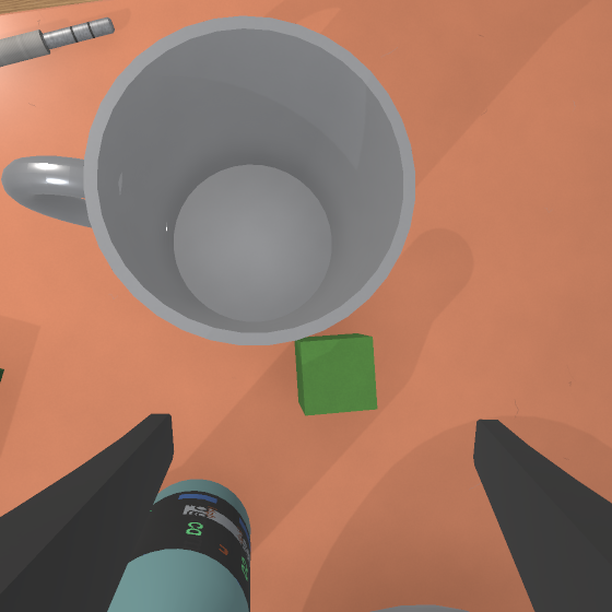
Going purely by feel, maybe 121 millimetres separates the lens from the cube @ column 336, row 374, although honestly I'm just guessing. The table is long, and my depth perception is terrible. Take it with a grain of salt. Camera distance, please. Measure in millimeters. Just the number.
202

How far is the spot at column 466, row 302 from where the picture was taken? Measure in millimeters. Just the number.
239

